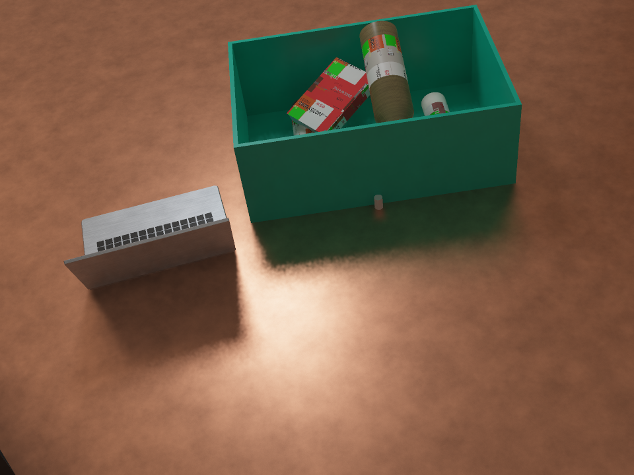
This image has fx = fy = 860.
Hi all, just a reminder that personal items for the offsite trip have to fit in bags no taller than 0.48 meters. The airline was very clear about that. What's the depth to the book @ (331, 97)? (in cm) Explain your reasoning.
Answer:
Real size ≈ 19.0 cm
Opposite edges: (307, 127), (359, 68)
Apparent size = √((359 − 307)² + (127 − 68)²) = 79 px
Distance from the camera = focal length × real size ÷ apparent size = 860 × 19.0 ÷ 79 = 206.8 cm
